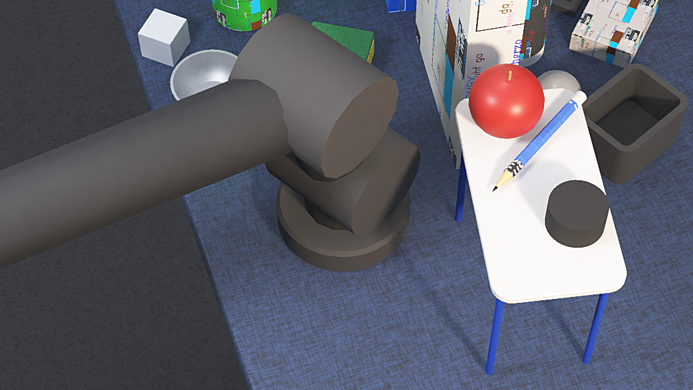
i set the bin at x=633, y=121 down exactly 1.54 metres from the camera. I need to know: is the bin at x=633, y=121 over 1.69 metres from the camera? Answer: no
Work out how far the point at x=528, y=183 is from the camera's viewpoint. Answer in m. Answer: 1.29 metres
